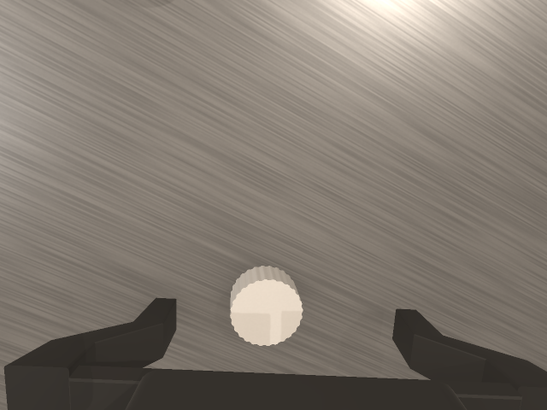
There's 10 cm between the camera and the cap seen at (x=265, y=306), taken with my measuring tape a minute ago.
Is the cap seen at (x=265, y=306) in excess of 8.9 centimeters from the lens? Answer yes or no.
Yes.
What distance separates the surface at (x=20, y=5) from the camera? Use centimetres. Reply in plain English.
The camera is 8.7 centimeters from the surface at (x=20, y=5).
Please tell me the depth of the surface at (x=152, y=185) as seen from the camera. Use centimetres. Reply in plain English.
The depth is 10 centimeters.
